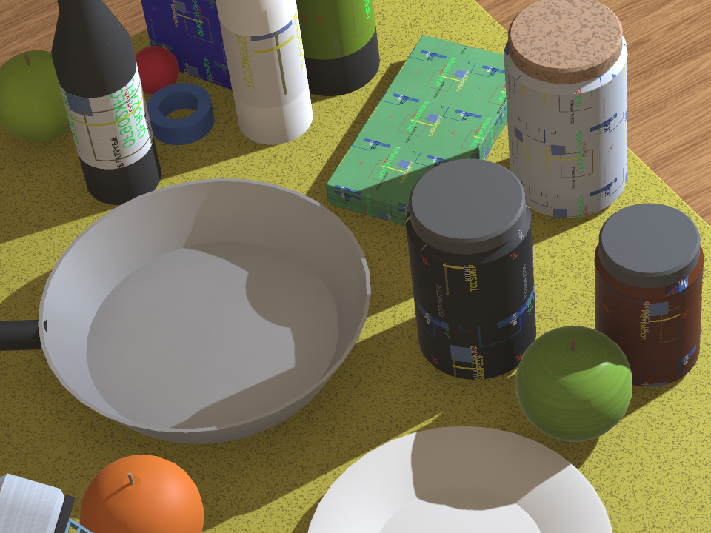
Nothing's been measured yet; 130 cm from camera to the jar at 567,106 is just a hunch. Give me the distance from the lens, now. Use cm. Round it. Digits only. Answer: 147
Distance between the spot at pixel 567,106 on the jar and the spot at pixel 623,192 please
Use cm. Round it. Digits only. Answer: 13
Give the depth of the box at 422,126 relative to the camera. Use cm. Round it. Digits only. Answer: 161
